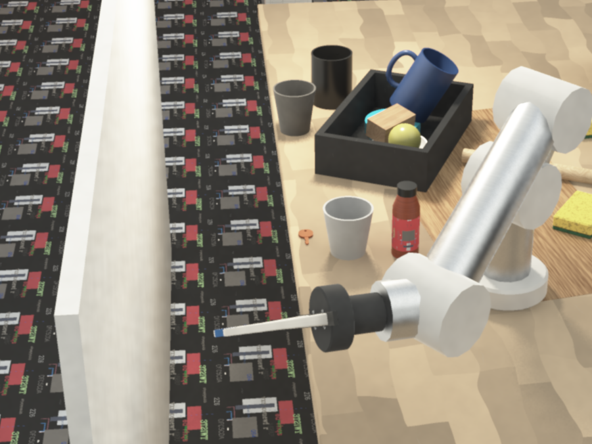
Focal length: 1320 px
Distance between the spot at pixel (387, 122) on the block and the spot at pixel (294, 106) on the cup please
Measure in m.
approx. 0.18 meters

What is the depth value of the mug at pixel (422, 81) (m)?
approx. 2.32 meters

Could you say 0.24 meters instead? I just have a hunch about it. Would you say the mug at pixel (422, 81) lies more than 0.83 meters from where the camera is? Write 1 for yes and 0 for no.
1

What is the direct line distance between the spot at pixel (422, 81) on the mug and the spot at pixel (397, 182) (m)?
approx. 0.22 meters

